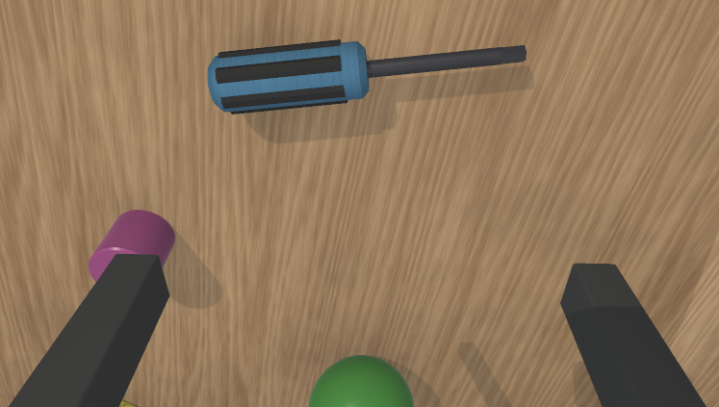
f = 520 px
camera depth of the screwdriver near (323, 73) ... 211 mm
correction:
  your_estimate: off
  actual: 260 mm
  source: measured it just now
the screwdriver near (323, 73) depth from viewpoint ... 260 mm
